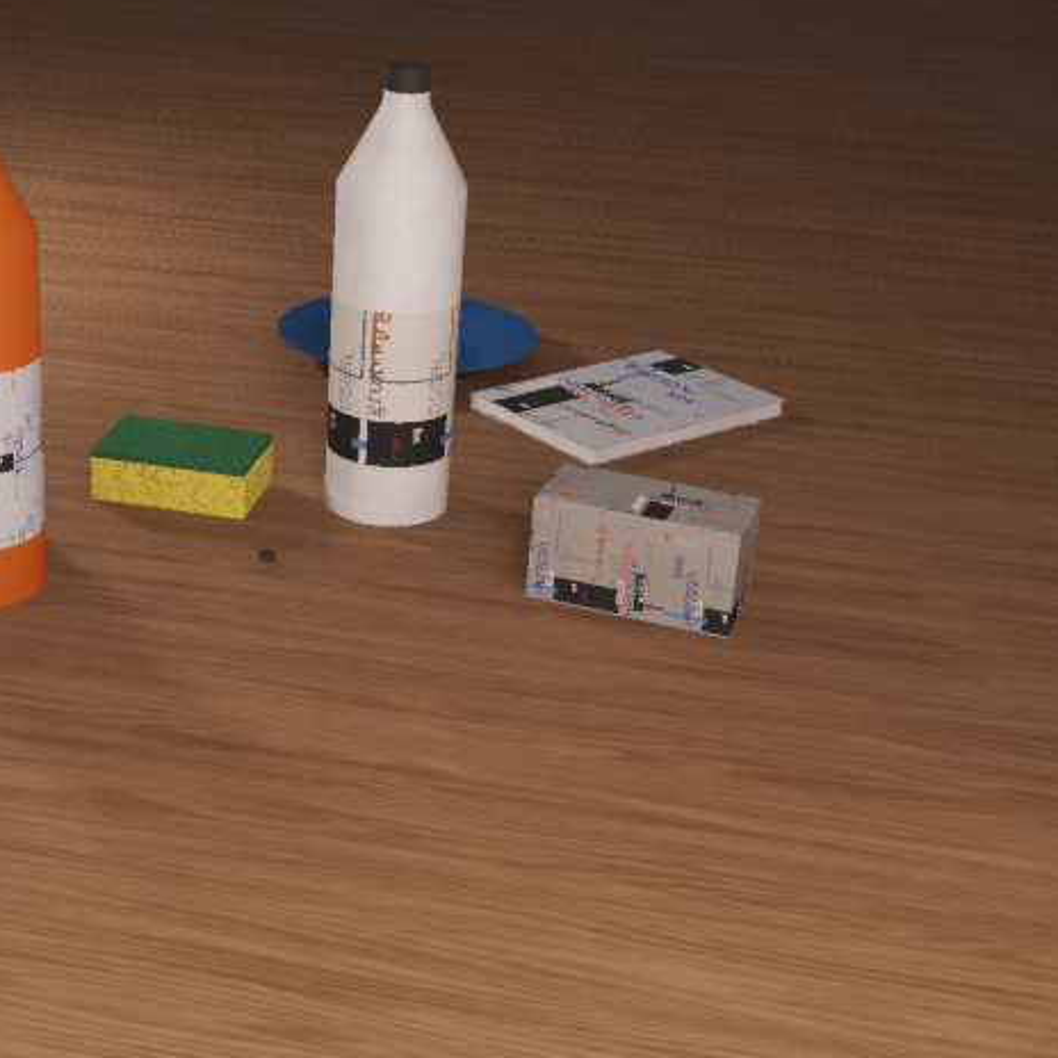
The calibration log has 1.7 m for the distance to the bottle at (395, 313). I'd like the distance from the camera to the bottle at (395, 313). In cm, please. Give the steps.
Distance ≈ 170.0 cm (from the question)
So the depth is 170.0 cm.
